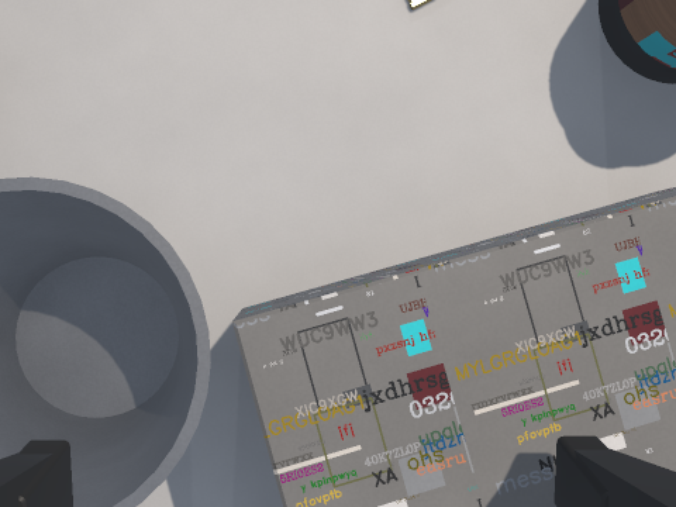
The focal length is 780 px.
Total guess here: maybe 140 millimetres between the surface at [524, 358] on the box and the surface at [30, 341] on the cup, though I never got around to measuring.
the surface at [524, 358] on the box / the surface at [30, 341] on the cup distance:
162 millimetres
